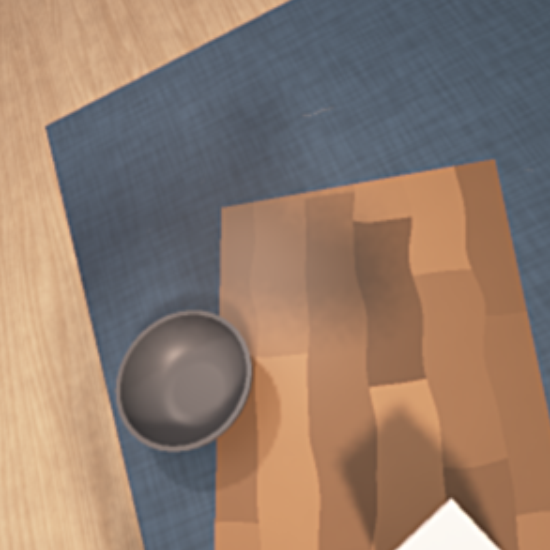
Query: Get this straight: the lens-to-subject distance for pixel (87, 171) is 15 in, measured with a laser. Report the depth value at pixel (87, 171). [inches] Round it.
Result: 15 in.
